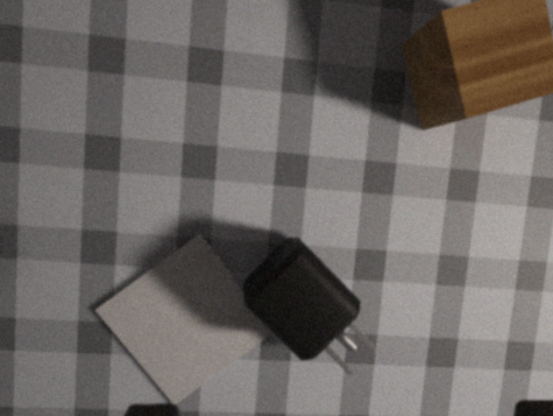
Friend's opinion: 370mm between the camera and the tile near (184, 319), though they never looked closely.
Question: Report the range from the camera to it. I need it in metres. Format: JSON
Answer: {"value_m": 0.173}

